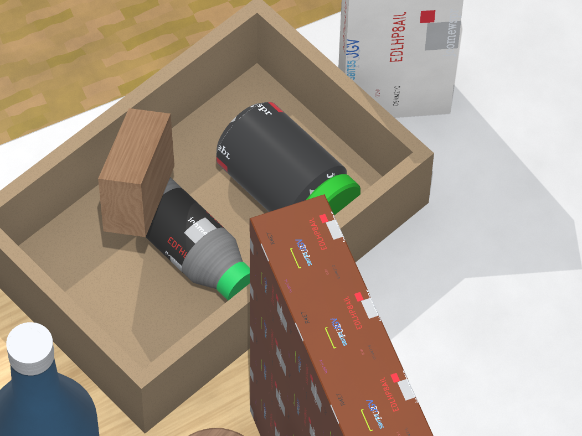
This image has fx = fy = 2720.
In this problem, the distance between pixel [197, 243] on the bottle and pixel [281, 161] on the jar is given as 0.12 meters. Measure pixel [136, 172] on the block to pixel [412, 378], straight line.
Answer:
0.35 meters
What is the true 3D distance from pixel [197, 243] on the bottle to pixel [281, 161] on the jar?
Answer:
0.12 meters
